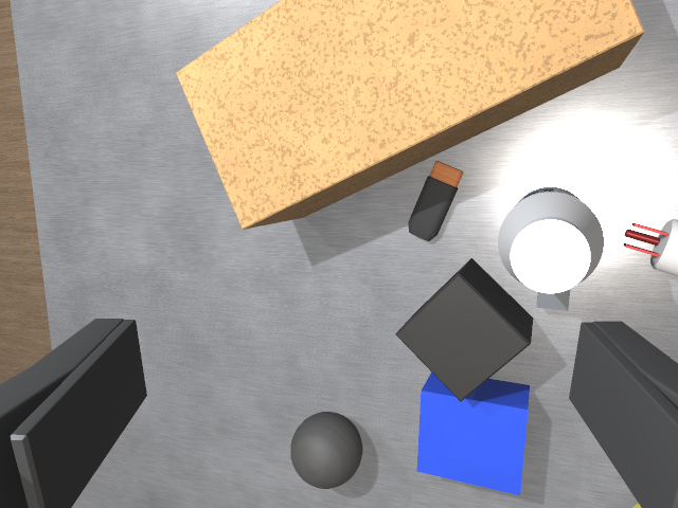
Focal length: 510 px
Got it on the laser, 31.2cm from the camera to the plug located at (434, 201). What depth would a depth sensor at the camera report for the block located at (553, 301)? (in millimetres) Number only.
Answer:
288
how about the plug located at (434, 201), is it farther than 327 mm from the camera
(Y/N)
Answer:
N.
